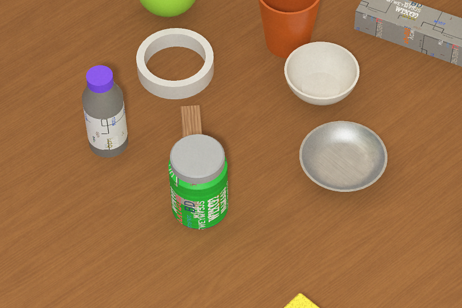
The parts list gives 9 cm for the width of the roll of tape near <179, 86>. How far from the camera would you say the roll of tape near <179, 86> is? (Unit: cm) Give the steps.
Physical size = 9.0 cm, as given
Endpoints: (137, 63), (213, 63)
Apparent size = 213 - 137 = 76 px
Focal length ~ 1380 px
Depth = focal length * physical size / apparent size = 1380 * 9.0 / 76 = 163.4 cm
